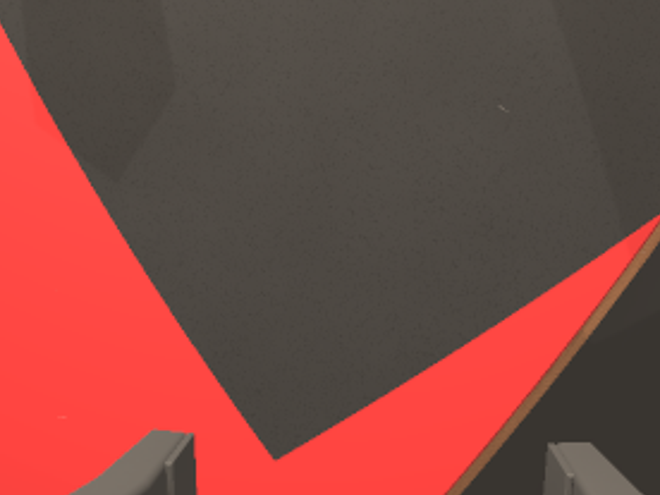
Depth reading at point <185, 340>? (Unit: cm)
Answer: 42.2 cm
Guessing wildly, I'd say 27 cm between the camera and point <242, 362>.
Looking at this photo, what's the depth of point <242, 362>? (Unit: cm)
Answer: 42.1 cm
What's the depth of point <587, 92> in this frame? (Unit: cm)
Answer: 39.4 cm
